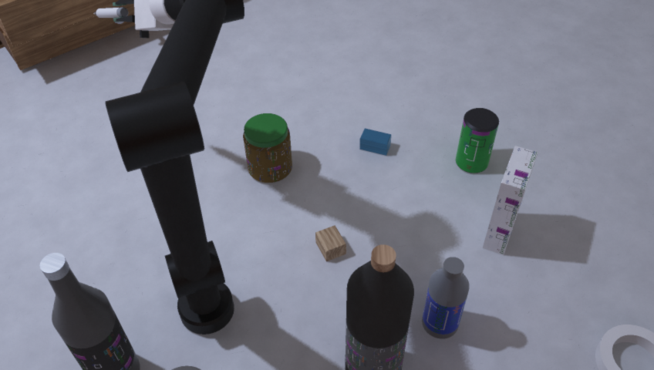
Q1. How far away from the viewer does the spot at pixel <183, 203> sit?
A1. Around 723 mm.

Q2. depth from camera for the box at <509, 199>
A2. Around 1053 mm.

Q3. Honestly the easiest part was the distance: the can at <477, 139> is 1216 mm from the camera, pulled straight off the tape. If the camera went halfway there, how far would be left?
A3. 608 mm.

